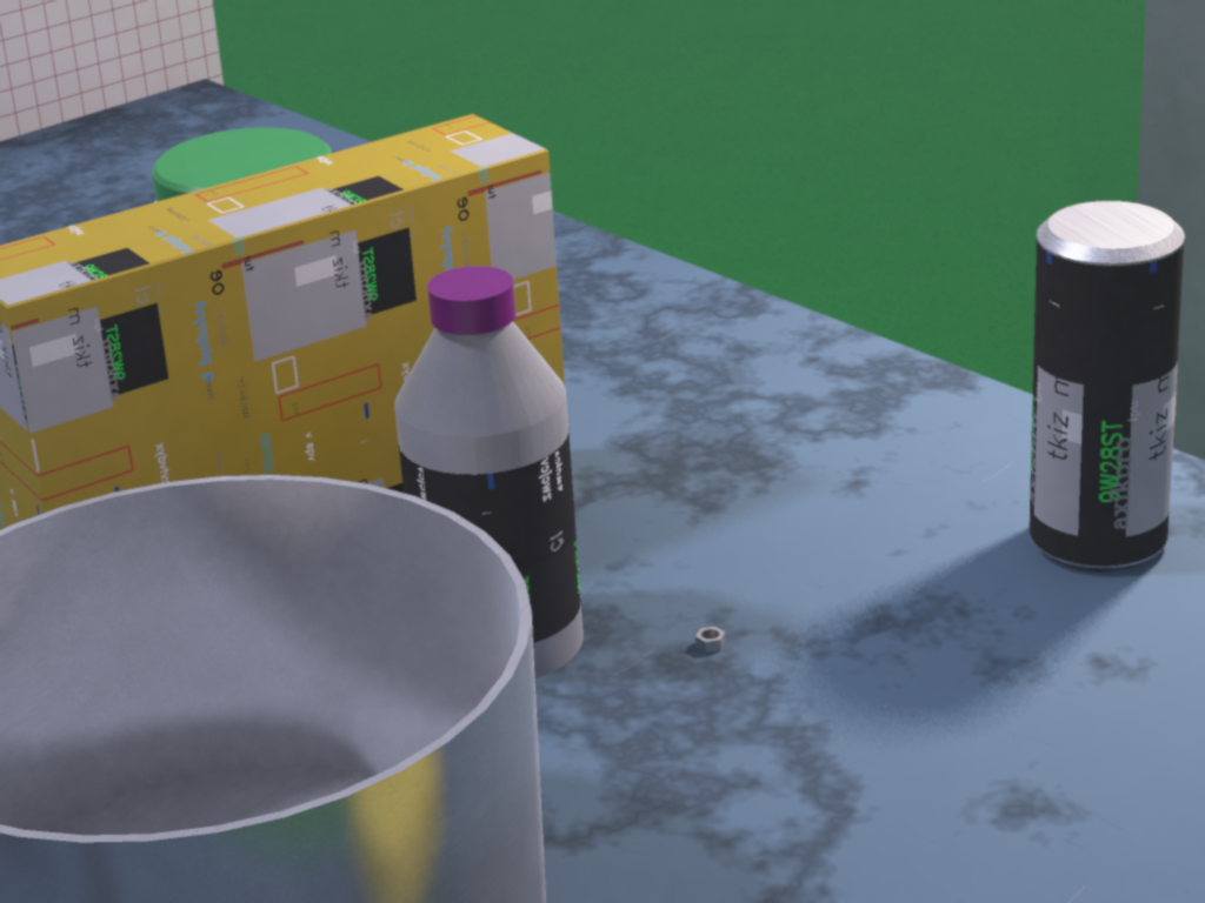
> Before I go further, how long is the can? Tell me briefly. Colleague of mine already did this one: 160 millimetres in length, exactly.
It's 160 millimetres long.
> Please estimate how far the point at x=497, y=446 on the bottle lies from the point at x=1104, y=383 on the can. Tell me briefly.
259 millimetres
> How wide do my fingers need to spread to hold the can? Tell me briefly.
59 millimetres
